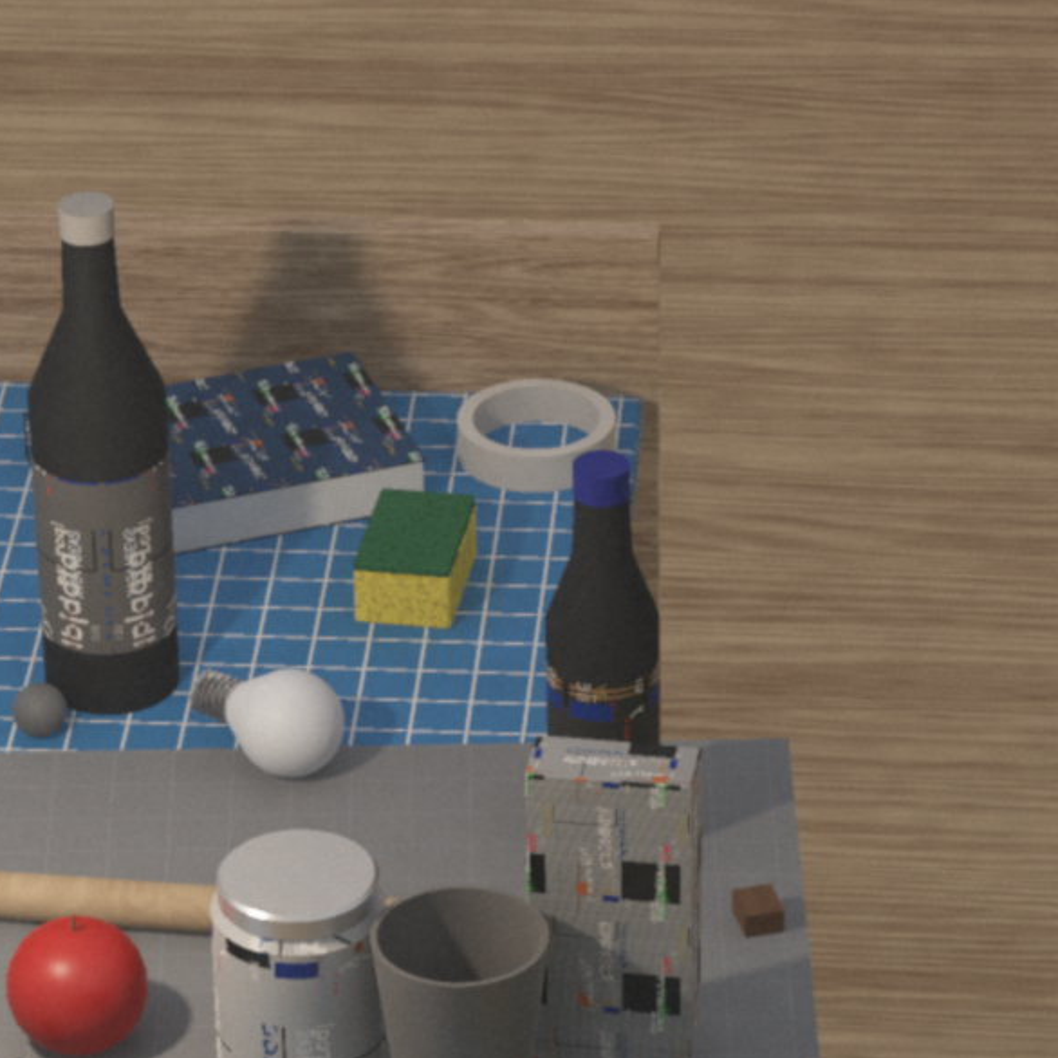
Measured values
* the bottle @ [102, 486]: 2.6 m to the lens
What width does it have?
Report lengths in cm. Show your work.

Distance ~ 260.0 cm (as stated)
Opposite edges: (30, 457), (169, 449)
Size in the image = sqrt((169 - 30)**2 + (457 - 449)**2) = 139 px
Focal length ~ 6000 px
True size = distance * size in the image / focal length = 260.0 * 139 / 6000 = 6.0 cm
